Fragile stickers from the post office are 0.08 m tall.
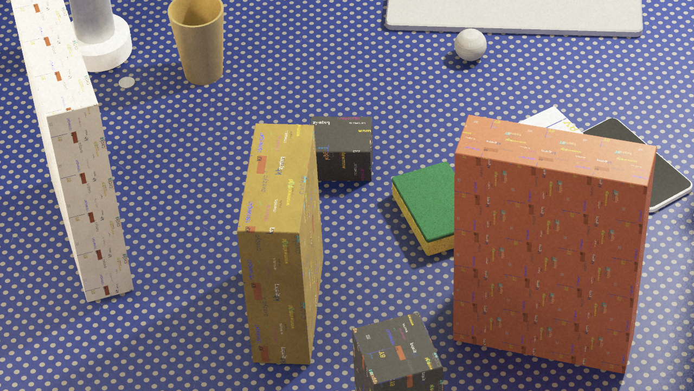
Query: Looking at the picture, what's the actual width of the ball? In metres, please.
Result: 0.04 m
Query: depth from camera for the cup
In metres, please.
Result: 2.12 m
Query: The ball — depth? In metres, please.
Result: 2.17 m
